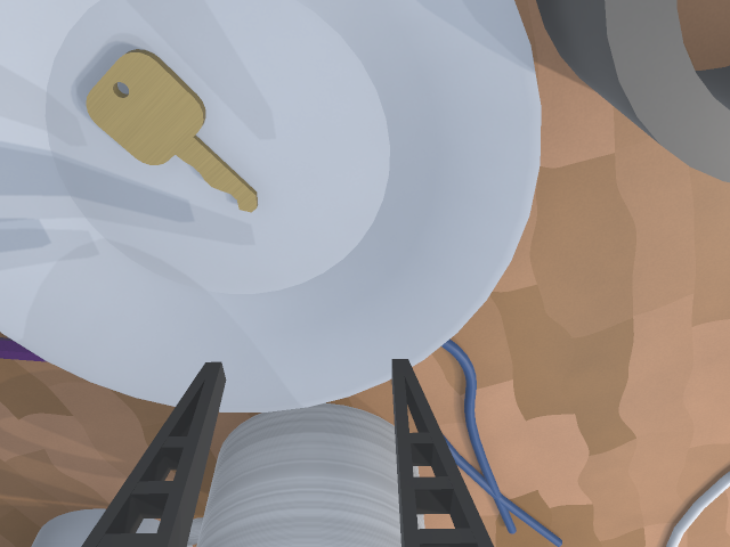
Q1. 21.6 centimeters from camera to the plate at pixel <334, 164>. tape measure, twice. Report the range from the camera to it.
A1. 21.6 centimeters

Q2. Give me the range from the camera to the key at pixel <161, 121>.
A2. about 20 centimeters

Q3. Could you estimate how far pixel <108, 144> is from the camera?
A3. about 21 centimeters

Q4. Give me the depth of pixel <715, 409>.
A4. about 31 centimeters

